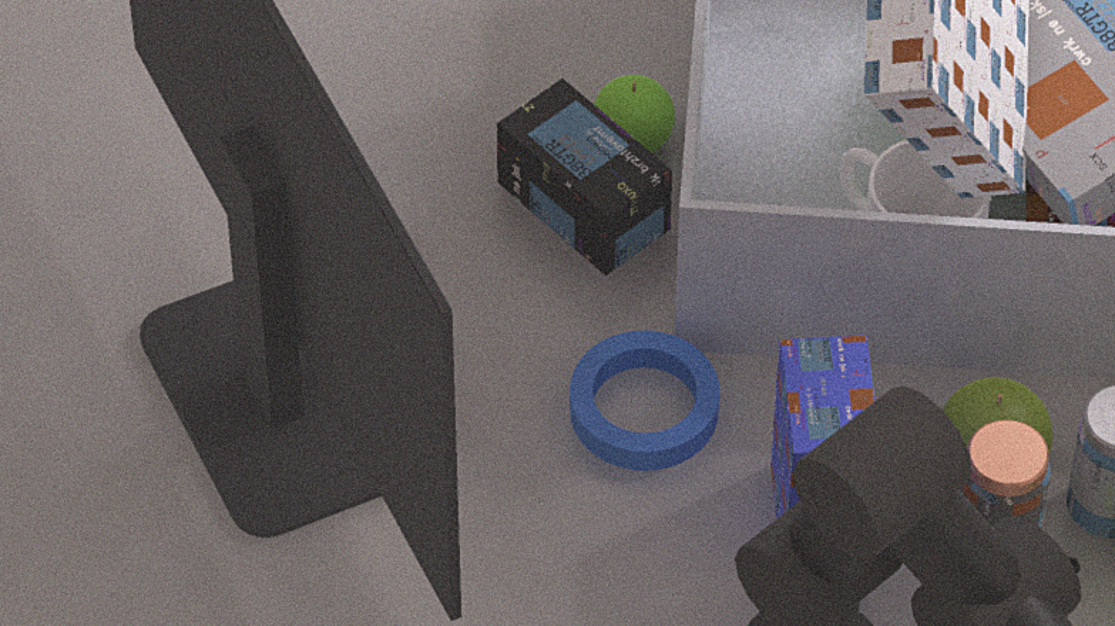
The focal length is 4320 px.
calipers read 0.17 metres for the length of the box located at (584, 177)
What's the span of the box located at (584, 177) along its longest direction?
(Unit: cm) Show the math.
Actual size ≈ 17.0 cm (given)
There's nothing to calculate: the length is 17.0 cm.
